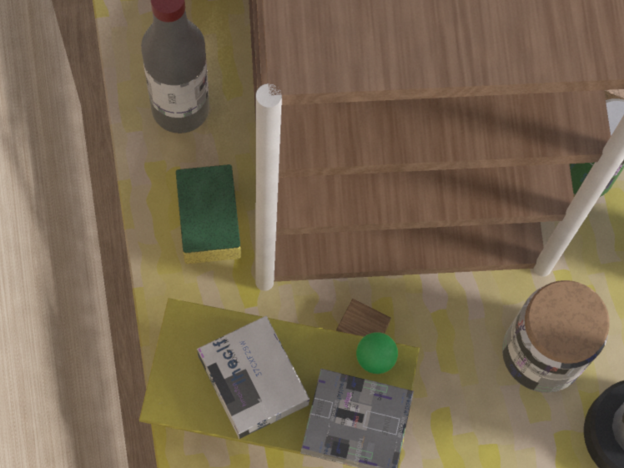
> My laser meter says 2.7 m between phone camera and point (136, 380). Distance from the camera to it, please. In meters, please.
2.7 m
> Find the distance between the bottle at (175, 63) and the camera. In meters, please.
1.55 m
